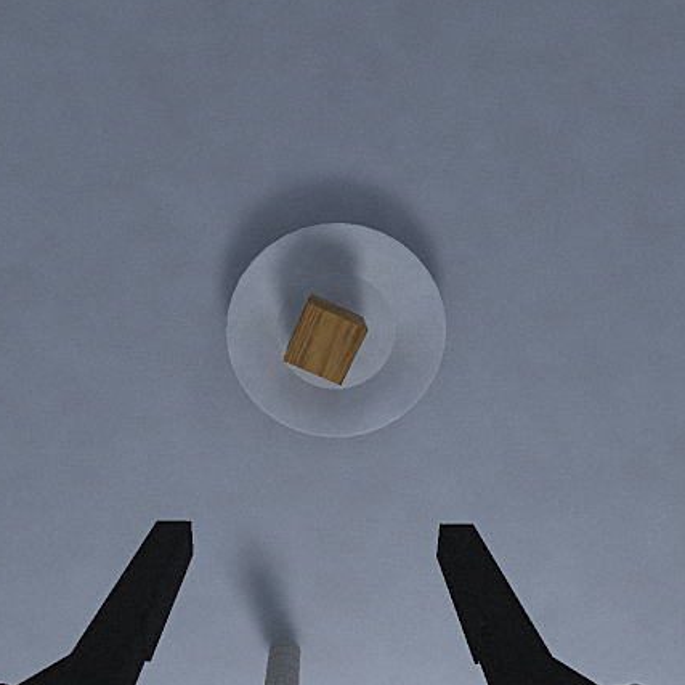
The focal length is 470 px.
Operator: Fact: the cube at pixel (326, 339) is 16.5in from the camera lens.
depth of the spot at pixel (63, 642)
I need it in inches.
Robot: 22.4in
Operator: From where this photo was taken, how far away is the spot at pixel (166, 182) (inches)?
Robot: 17.4in
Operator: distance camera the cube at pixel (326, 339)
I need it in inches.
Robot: 16.5in
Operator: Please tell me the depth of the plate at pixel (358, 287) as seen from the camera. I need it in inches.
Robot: 18.4in
